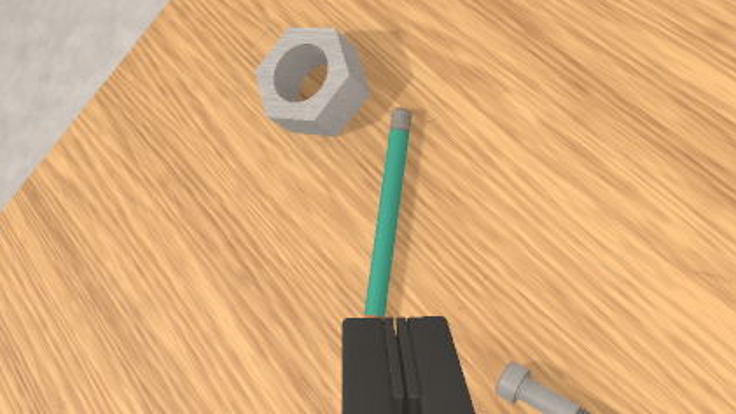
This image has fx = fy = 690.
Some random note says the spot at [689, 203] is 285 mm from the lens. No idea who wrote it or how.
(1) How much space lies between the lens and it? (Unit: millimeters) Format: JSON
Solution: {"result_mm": 226}
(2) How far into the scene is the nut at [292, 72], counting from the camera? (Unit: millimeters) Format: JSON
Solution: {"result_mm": 291}
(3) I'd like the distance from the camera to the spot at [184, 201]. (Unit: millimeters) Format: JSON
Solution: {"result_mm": 311}
